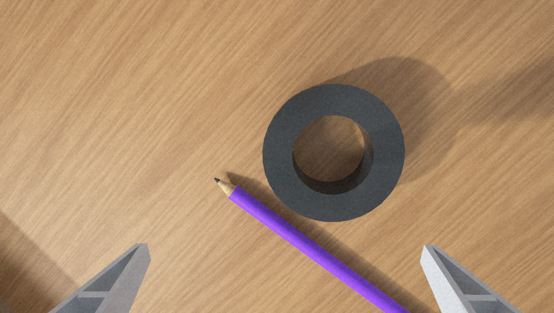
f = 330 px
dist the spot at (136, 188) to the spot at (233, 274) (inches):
2.5
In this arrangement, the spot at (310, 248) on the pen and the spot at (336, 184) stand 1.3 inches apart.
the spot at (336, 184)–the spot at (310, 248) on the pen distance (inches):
1.3
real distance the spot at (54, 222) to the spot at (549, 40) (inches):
9.6
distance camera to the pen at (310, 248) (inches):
6.2
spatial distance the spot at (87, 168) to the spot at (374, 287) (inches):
5.9
